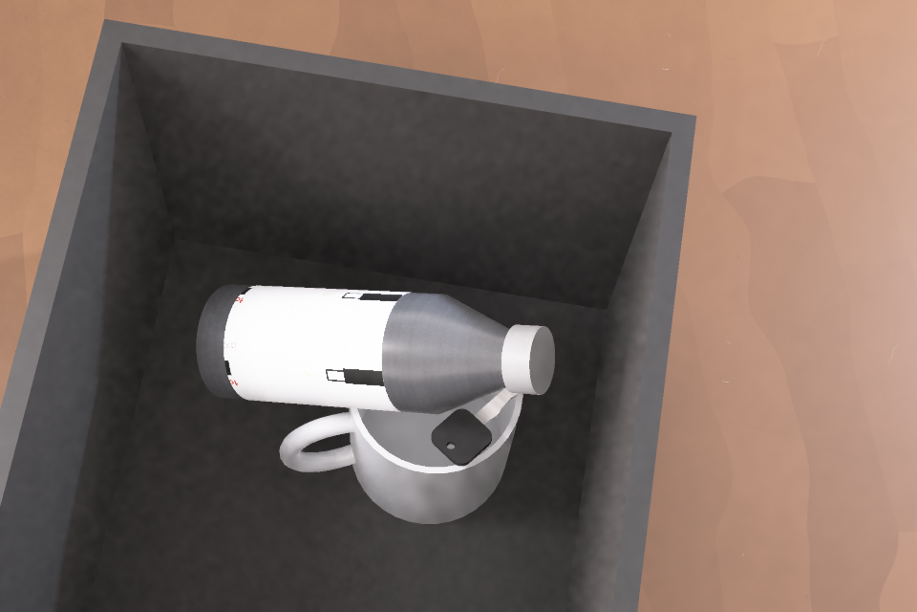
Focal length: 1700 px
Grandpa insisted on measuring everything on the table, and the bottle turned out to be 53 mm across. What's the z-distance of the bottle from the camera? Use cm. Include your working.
Real size ≈ 5.3 cm (from the question)
Edge pixels: (372, 408), (378, 291)
Size in pixels = √((378 - 372)² + (408 - 291)²) = 117 px
Distance from the camera = focal length × real size / size in pixels = 1700 × 5.3 / 117 = 77.0 cm
